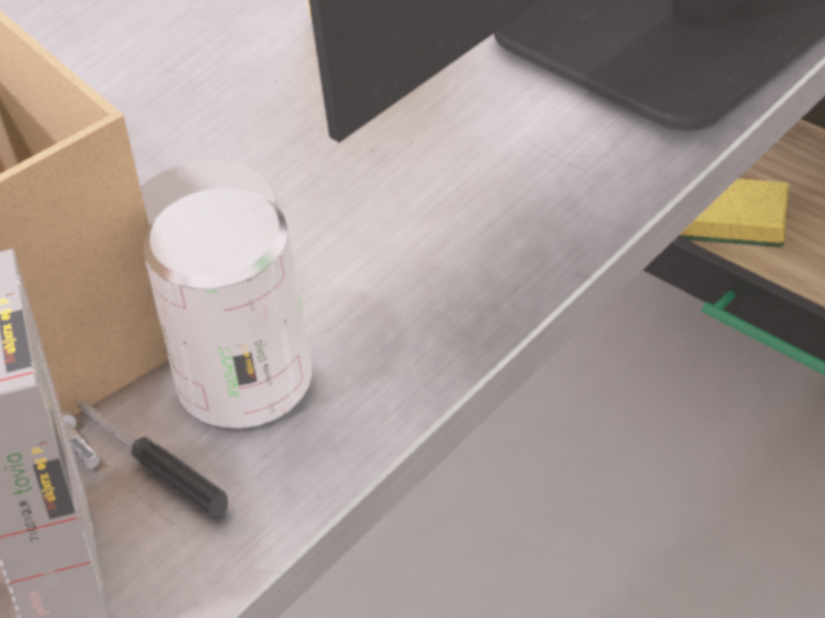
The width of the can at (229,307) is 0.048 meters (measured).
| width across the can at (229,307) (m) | 0.048 |
